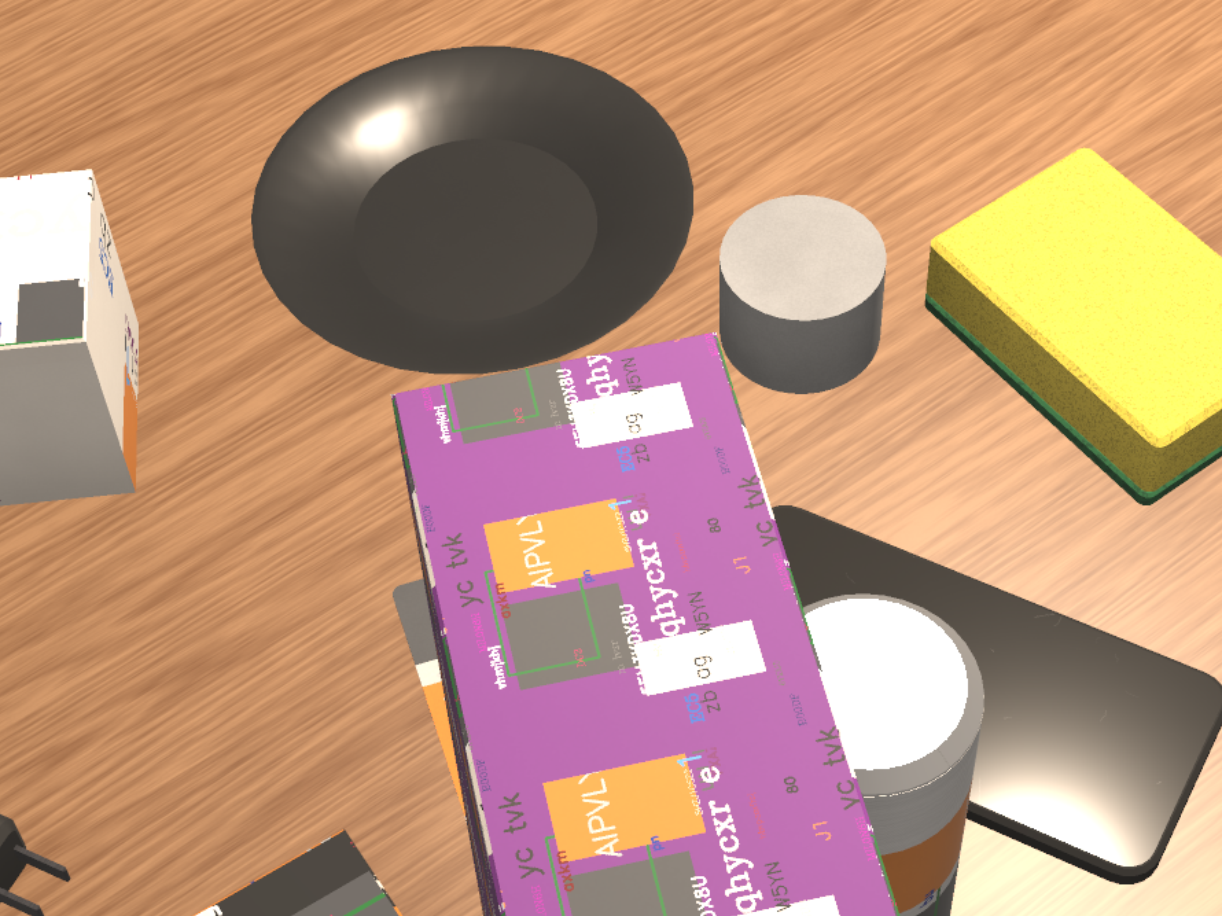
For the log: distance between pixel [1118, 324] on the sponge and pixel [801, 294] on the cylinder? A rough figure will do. The distance is about 10cm.
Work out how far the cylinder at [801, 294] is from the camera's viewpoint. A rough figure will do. Roughly 75cm.
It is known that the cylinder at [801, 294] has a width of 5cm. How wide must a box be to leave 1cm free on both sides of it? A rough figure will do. That would be 7cm.
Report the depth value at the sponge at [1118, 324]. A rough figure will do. It's 75cm away.
